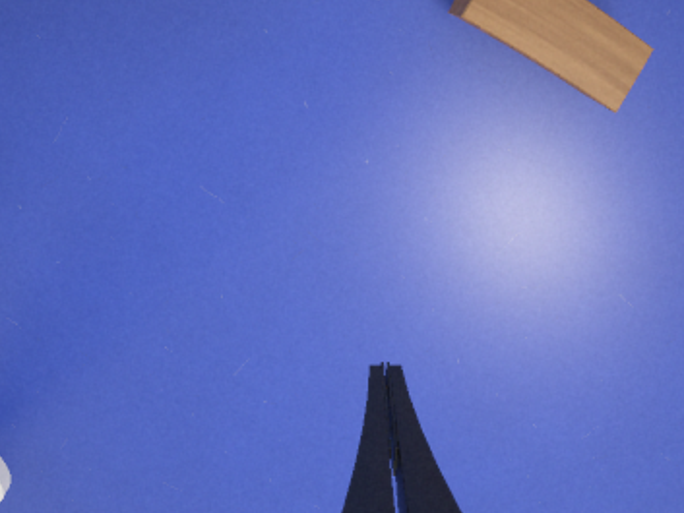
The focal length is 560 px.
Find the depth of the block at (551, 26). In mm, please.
203 millimeters
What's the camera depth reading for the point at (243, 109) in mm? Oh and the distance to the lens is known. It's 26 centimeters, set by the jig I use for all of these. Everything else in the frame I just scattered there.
260 millimeters
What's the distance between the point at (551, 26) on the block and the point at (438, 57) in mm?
58 millimeters
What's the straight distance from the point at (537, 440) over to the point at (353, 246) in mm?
200 millimeters
